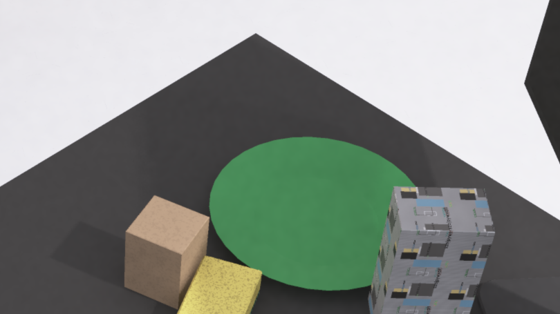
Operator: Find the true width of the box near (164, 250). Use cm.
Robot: 9
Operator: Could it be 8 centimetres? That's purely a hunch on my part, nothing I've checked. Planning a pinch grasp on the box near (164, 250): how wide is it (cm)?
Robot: 9
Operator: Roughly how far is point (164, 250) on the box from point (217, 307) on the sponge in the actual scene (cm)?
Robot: 8
